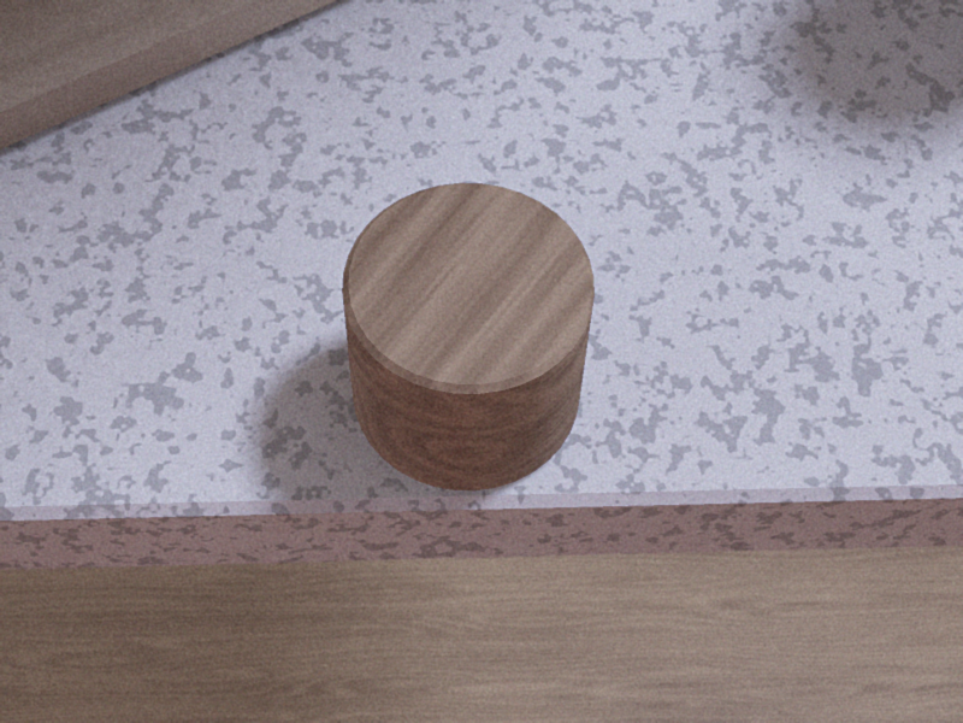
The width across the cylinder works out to 4.3cm.
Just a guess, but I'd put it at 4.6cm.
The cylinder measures 4.3cm across.
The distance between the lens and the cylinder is 28.6cm.
